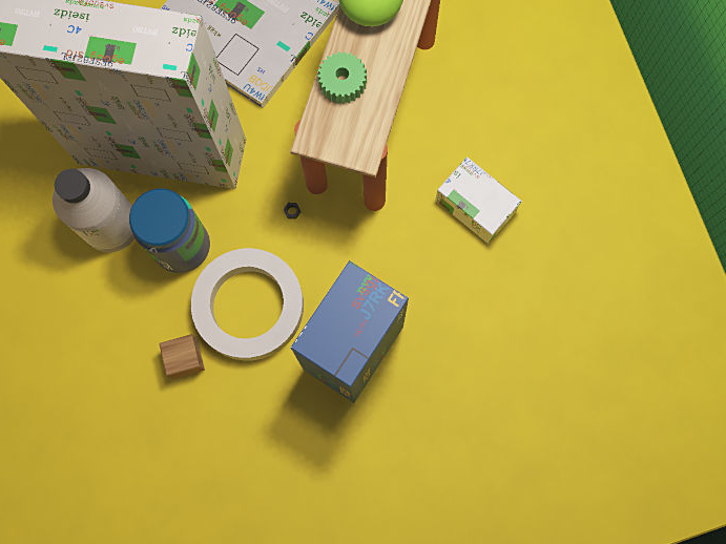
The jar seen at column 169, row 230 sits 91.5 cm from the camera.
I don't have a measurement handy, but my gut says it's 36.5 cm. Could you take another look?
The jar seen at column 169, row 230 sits 91.5 cm from the camera.
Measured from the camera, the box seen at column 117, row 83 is 79.6 cm away.
